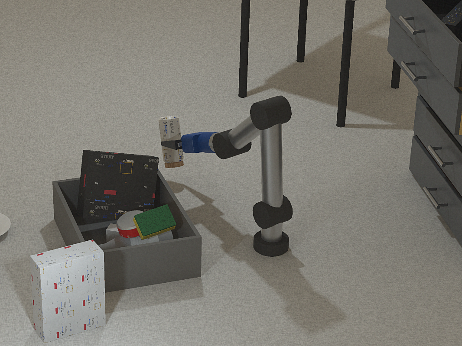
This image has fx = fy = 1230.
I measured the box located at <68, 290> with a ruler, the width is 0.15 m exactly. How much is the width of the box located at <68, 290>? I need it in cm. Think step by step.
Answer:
True size = 15.0 cm (your figure)
Answer: 15.0 cm
